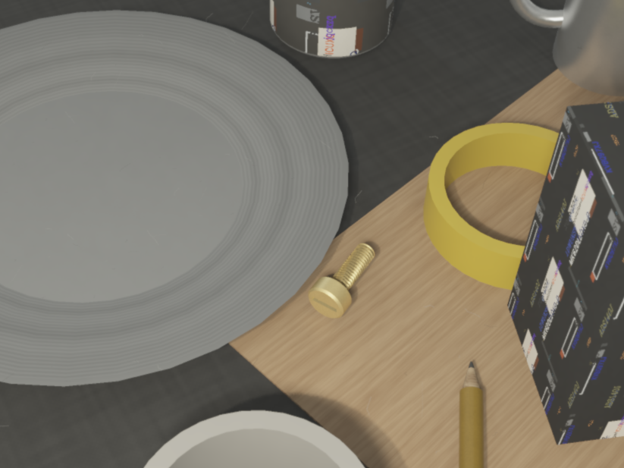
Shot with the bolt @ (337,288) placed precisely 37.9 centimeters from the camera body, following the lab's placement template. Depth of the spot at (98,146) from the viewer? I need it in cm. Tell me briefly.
Depth: 44.3 centimeters.
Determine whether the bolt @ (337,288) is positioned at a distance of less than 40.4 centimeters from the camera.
yep
